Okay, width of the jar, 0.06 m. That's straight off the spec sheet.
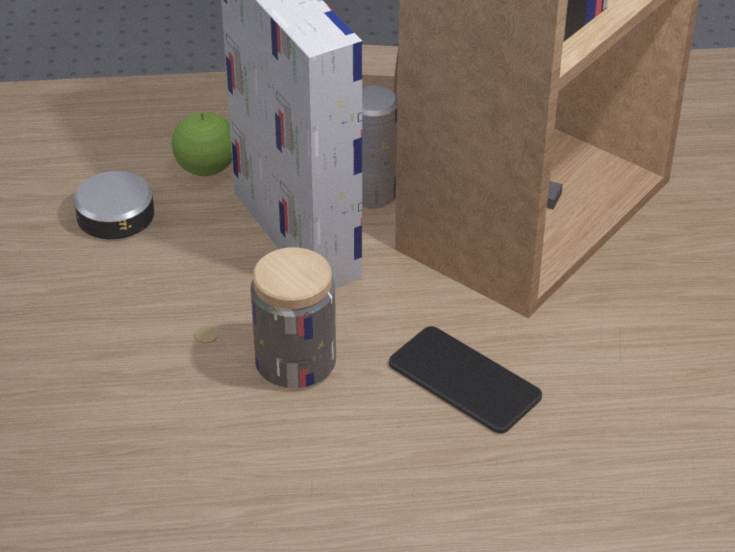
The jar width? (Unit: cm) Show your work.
Actual span = 6.0 cm (from the question)
No estimate is needed, so the answer is 6.0 cm.
